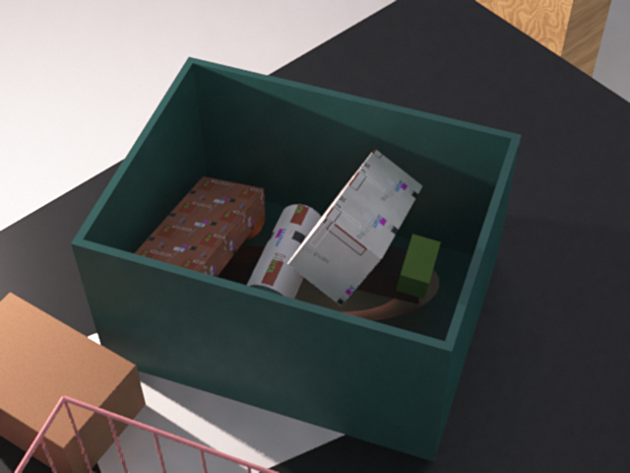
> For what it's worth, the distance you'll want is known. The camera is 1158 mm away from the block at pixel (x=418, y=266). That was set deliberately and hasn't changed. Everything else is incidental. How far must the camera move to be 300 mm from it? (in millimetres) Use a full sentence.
It works out to 858 mm.
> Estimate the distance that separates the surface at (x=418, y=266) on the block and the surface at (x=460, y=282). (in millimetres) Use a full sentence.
Taking depth into account, the surface at (x=418, y=266) on the block and the surface at (x=460, y=282) are 196 mm apart.
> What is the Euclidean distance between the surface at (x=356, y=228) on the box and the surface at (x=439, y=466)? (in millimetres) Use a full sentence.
A string stretched from the surface at (x=356, y=228) on the box to the surface at (x=439, y=466) would measure 295 mm.
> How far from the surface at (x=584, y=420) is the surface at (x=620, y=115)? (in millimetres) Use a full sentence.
A string stretched from the surface at (x=620, y=115) to the surface at (x=584, y=420) would measure 501 mm.
